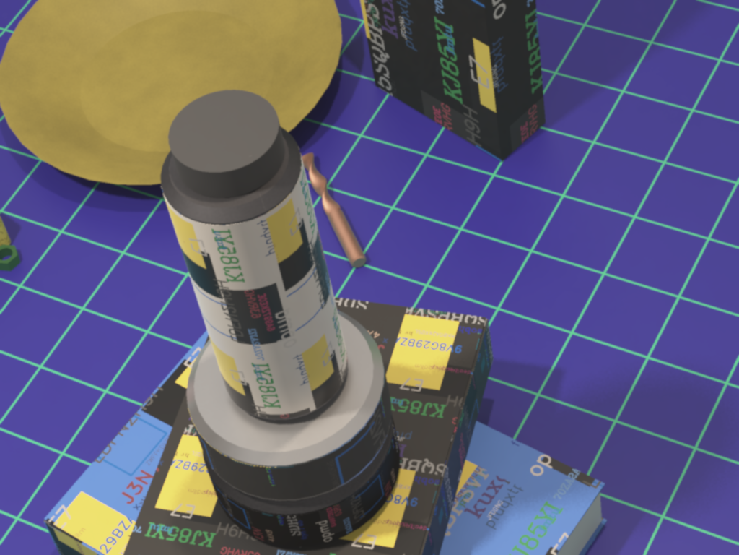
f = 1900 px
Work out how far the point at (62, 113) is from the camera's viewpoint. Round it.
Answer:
110 cm.
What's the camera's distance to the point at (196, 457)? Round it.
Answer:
87 cm.
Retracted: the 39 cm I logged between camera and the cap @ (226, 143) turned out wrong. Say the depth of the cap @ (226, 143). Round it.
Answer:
69 cm.
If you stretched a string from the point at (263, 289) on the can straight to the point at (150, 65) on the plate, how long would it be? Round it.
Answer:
44 cm.
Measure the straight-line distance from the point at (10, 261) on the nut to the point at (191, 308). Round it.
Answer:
11 cm.
